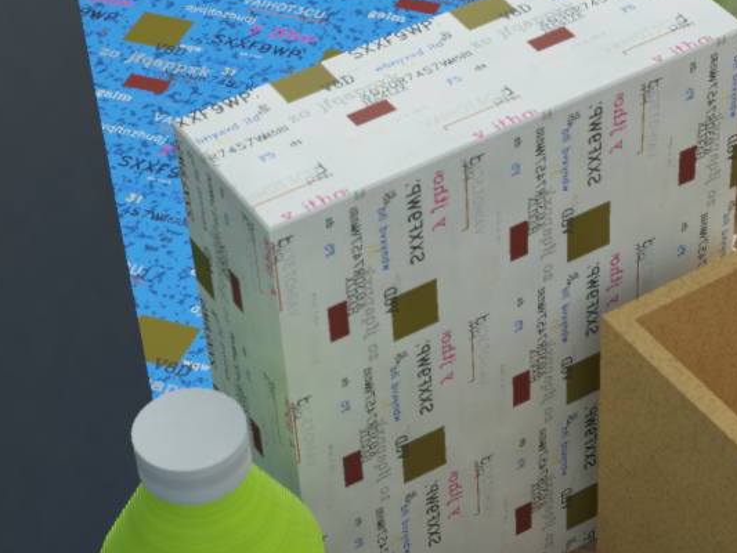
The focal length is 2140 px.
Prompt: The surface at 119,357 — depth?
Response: I'd say 1333 millimeters.

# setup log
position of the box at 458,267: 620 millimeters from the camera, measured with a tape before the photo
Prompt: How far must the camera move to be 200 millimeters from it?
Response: It works out to 420 millimeters.

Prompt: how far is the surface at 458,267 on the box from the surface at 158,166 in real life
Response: 1620 millimeters

